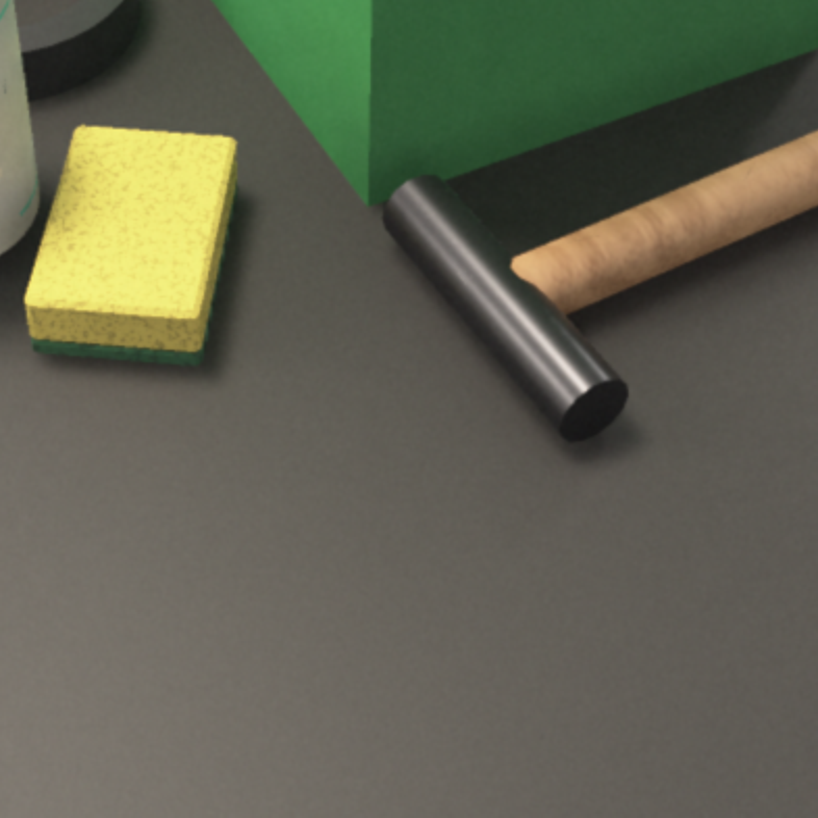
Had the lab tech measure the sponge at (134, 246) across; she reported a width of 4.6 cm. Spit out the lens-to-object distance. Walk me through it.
True span ≈ 4.6 cm (as stated)
Edges: (46, 227), (222, 263)
Span in pixels = √((222 − 46)² + (263 − 227)²) = 180 px
Focal length ≈ 2090 px
Distance = focal length × true span ÷ span in pixels = 2090 × 4.6 ÷ 180 = 53.4 cm
